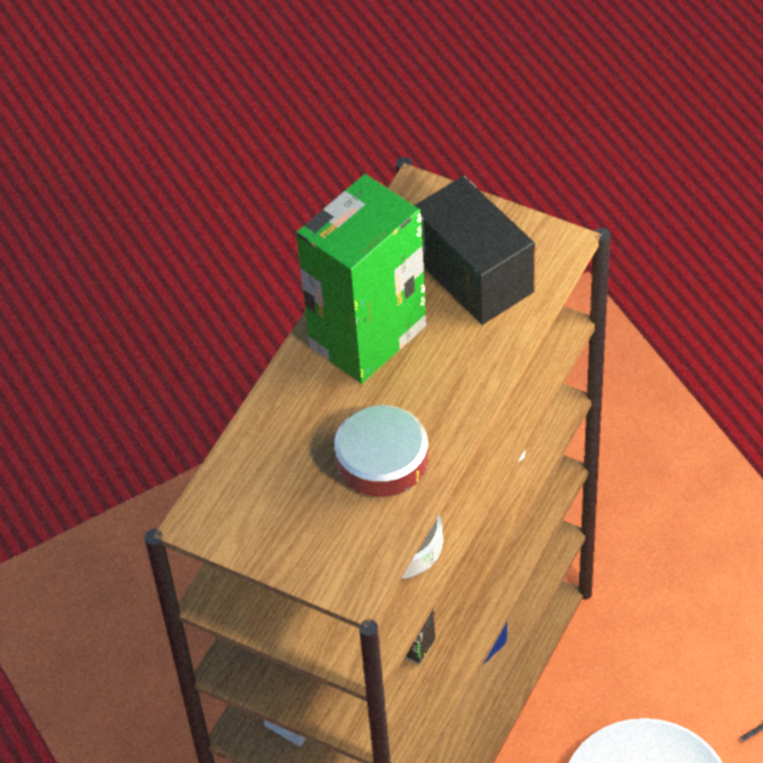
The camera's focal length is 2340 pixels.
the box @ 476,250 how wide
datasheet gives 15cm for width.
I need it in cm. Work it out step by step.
Physical size ≈ 15.0 cm (your figure)
No estimate is needed, so the answer is 15.0 cm.
